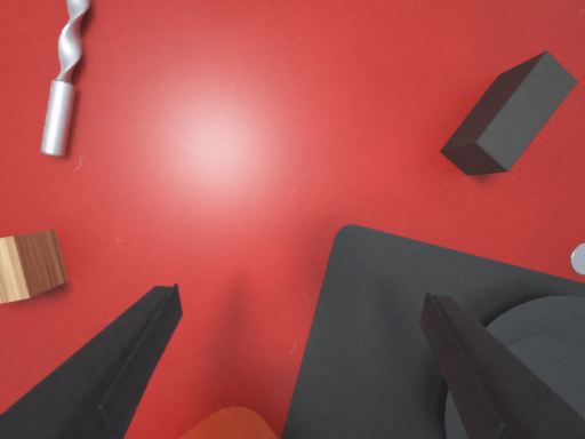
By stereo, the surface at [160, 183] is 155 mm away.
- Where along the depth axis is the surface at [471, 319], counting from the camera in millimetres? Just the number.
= 66
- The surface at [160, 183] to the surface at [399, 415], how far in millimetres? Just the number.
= 181
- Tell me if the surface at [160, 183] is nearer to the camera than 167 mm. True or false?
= True.
